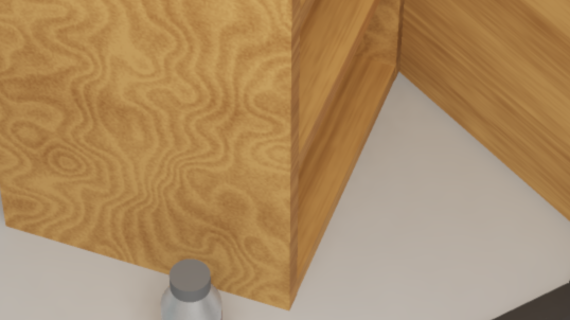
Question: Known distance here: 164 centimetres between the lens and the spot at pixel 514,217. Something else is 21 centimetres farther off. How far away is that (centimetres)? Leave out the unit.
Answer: 185

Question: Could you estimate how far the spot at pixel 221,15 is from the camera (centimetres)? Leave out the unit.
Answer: 136

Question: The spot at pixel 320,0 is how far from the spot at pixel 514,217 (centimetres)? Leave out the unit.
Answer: 24

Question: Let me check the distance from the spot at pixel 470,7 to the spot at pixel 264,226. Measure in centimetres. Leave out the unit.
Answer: 25

